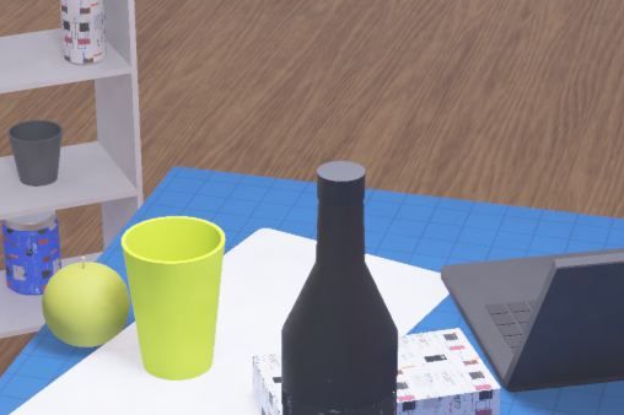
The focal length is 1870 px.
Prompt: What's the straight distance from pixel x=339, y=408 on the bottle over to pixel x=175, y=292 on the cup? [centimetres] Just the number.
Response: 30.8

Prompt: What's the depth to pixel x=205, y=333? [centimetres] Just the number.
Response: 150.2

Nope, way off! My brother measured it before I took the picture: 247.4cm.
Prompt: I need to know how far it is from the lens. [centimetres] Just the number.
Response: 247.4

